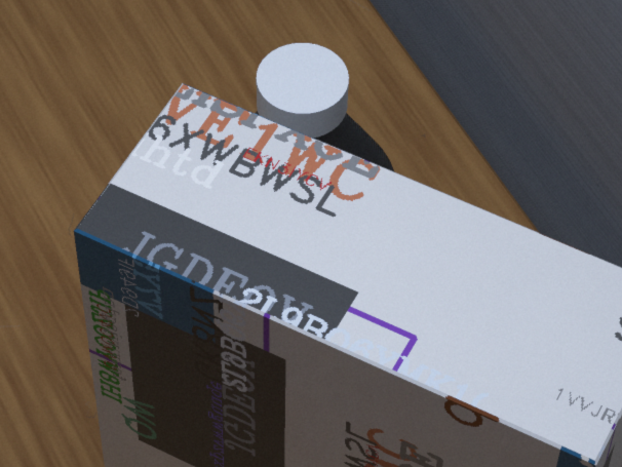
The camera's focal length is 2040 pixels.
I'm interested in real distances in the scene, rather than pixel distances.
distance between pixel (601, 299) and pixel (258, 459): 129 mm
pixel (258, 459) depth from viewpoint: 646 mm
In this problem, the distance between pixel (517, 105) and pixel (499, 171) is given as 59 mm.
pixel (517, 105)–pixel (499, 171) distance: 59 mm
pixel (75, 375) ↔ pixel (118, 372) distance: 185 mm
